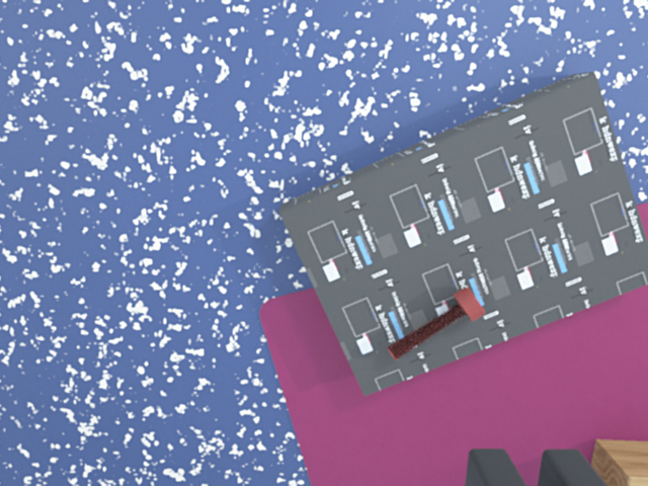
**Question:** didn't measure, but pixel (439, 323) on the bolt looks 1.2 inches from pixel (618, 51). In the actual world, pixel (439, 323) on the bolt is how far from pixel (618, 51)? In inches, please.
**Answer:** 7.5 inches.

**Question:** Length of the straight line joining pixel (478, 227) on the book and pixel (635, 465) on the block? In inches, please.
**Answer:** 7.5 inches.

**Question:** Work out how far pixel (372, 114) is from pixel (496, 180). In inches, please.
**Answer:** 3.2 inches.

